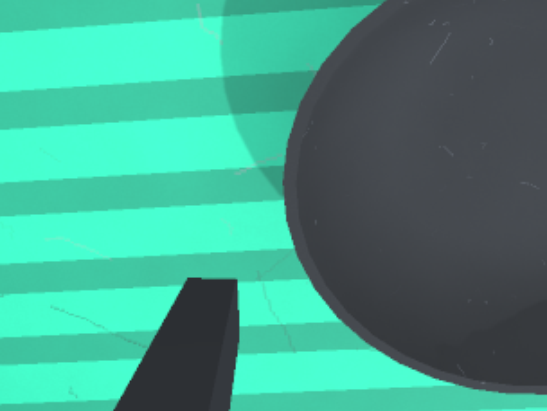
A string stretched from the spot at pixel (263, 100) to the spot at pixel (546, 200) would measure 3 inches.
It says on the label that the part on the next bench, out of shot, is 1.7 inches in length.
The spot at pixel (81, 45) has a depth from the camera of 9 inches.
